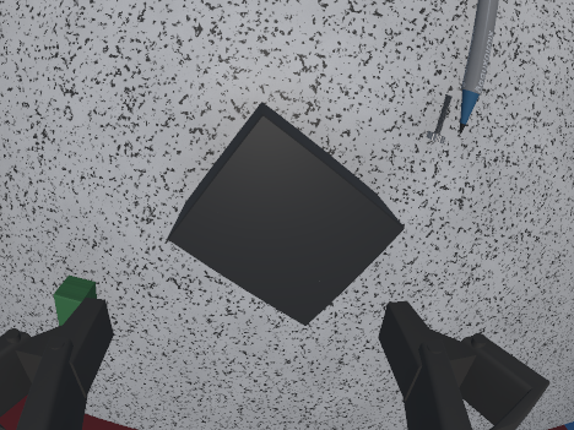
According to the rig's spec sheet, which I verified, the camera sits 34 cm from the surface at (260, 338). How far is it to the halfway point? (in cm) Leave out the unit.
17

